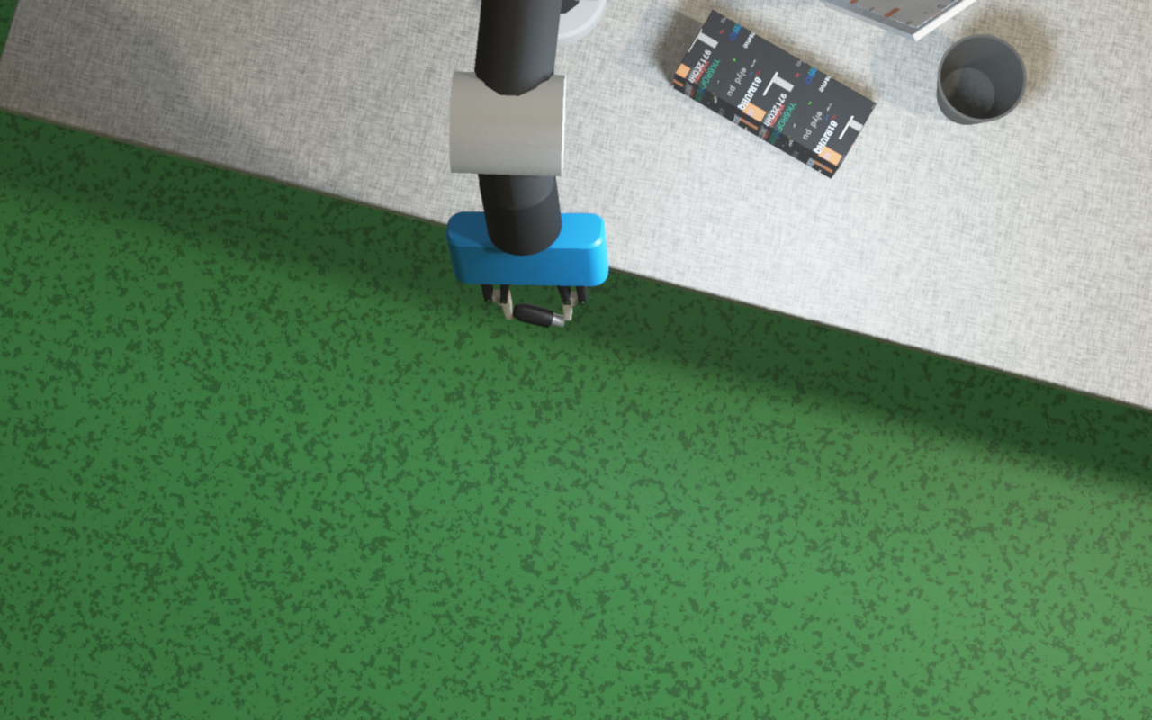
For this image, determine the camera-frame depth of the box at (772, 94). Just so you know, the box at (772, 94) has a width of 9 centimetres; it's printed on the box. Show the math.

Real size ≈ 9.0 cm, as given
Edges: (750, 131), (794, 56)
Size in the image = √((794 − 750)² + (131 − 56)²) = 87 px
Focal length ≈ 1930 px
Depth = focal length × real size / size in the image = 1930 × 9.0 / 87 = 199.7 cm
